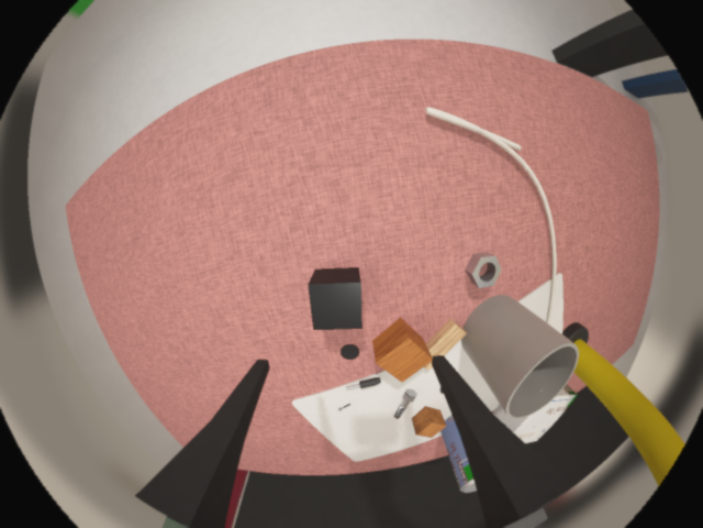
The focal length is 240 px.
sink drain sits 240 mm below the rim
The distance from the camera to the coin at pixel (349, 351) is 249 mm.
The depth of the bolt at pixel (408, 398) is 252 mm.
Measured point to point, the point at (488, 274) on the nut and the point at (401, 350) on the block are 122 mm apart.
